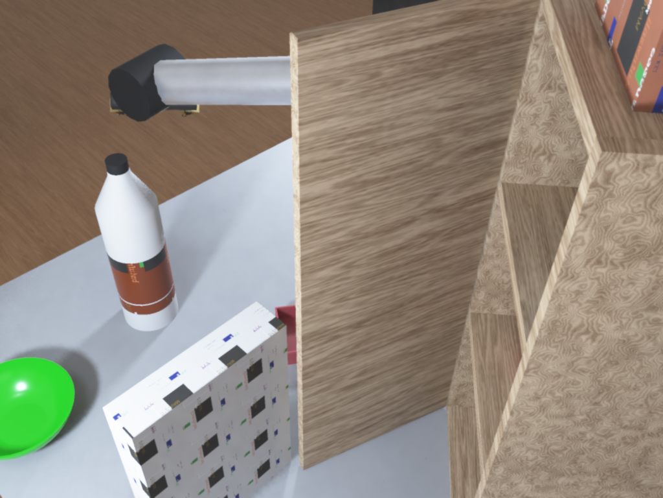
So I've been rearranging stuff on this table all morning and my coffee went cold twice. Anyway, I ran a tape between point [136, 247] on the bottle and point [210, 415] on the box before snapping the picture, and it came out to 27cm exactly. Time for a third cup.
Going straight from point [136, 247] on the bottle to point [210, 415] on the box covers 27cm.
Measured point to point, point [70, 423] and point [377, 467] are 34.3cm apart.
